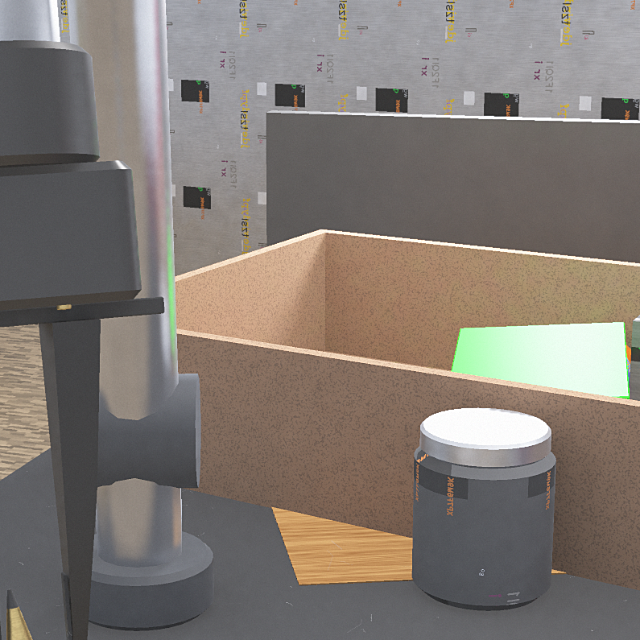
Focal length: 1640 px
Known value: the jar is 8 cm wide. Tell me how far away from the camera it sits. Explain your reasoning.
Physical size = 8.0 cm (as stated)
Opposite edges: (413, 508), (553, 510)
Apparent size = sqrt((553 - 413)^2 + (510 - 508)^2) = 140 px
Distance = focal length * physical size / apparent size = 1640 * 8.0 / 140 = 93.7 cm
